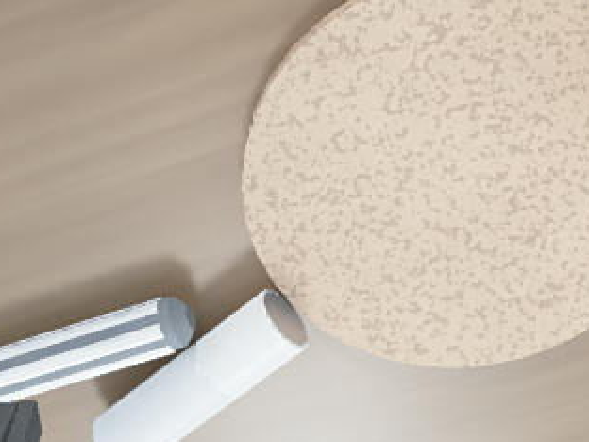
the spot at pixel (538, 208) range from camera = 8.8 inches
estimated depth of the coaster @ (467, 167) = 8.6 inches
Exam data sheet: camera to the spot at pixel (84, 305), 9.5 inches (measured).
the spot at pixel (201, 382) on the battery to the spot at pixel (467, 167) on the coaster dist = 2.7 inches
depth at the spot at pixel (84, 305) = 9.5 inches
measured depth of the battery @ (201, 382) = 9.2 inches
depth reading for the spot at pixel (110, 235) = 9.2 inches
